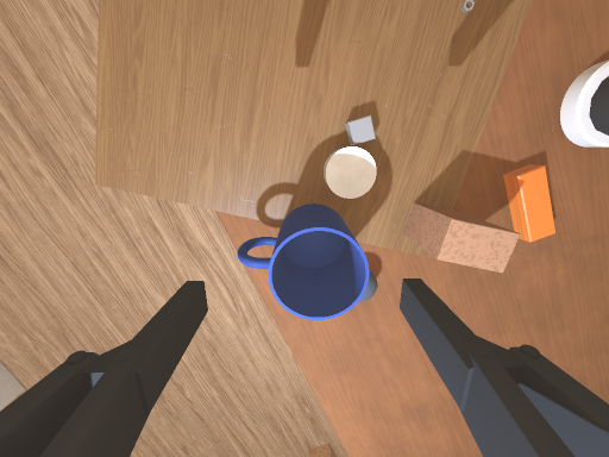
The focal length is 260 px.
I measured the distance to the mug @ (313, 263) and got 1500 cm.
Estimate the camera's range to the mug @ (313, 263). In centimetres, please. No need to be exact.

I think there's been a mix-up: it looks like 34 cm, not 1500 cm.

